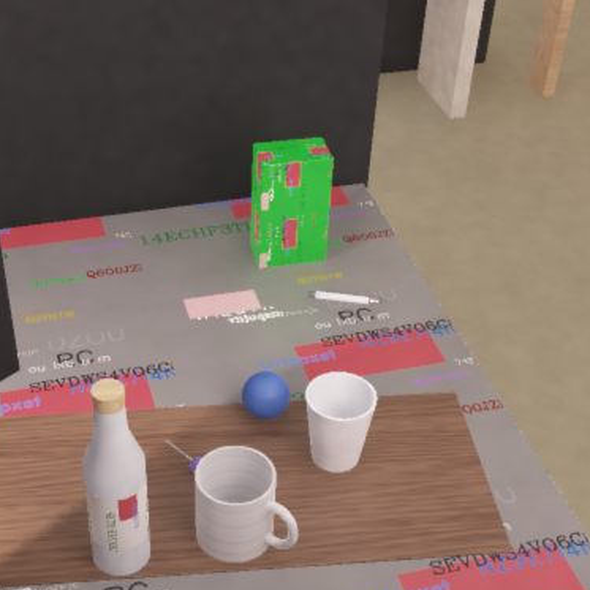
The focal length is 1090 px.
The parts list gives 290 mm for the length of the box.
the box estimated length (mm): 290
